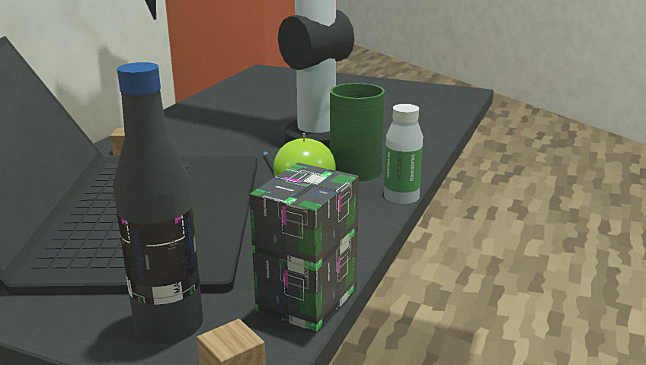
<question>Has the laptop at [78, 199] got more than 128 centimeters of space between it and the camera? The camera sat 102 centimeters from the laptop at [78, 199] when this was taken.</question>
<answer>no</answer>
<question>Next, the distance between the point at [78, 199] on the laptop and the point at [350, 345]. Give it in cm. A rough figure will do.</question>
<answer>~138 centimeters</answer>
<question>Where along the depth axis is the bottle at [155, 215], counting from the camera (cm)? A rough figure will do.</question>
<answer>~66 centimeters</answer>
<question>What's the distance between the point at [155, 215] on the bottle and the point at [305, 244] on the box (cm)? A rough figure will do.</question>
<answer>~16 centimeters</answer>
